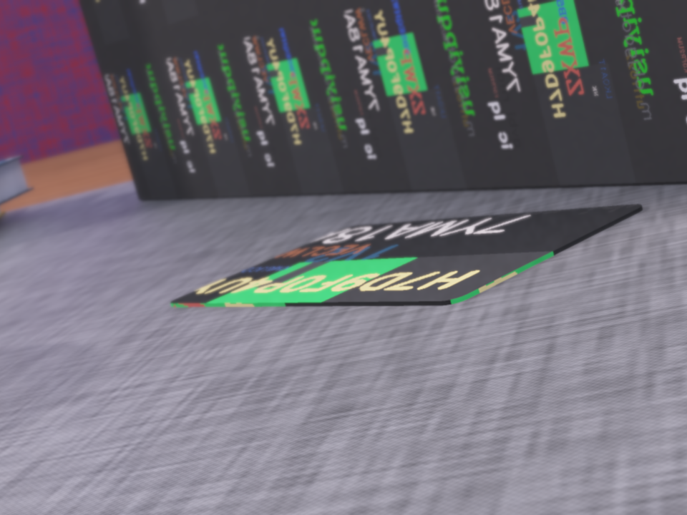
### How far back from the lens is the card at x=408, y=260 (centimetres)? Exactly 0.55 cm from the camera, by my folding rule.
I think there's been a mix-up: it looks like 25.3 cm, not 0.55 cm.

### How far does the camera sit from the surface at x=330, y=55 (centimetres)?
Around 35.1 cm.

